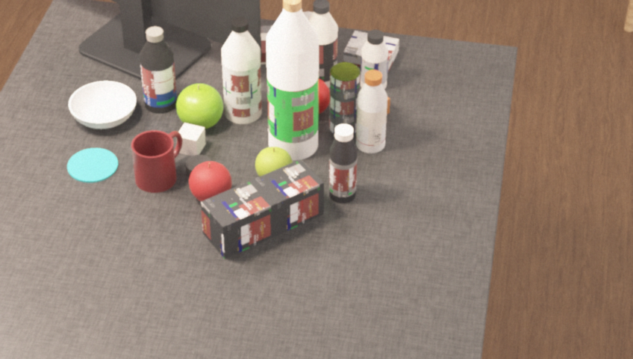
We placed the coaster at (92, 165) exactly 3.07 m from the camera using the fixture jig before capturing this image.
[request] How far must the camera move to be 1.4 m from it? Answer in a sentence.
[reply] That would be 1.67 m.
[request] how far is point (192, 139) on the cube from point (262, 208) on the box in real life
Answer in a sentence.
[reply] As the crow flies, point (262, 208) on the box to point (192, 139) on the cube is 0.33 m.
